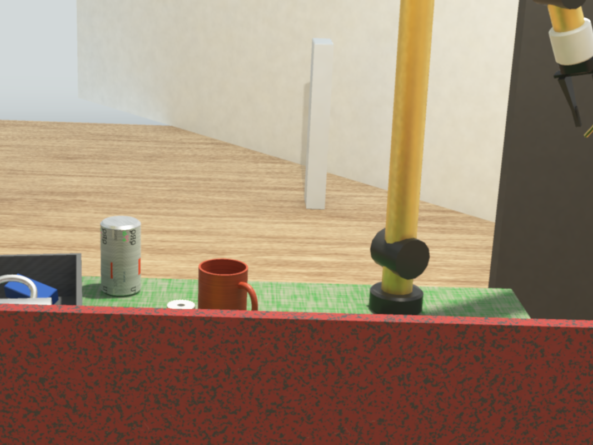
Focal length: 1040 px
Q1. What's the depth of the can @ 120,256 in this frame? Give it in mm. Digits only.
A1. 1687

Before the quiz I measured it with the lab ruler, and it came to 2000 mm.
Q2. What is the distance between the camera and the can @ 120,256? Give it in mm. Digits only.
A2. 2000

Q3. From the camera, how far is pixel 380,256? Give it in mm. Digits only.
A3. 1990

